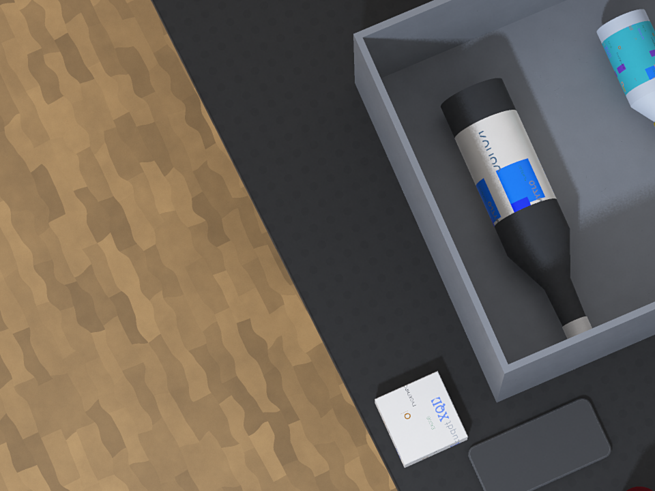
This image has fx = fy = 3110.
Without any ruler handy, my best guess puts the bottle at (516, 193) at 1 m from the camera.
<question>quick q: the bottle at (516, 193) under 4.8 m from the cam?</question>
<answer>Yes</answer>
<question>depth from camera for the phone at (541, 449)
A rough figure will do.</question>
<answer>3.5 m</answer>
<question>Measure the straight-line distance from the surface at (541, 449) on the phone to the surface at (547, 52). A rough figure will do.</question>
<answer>0.5 m</answer>
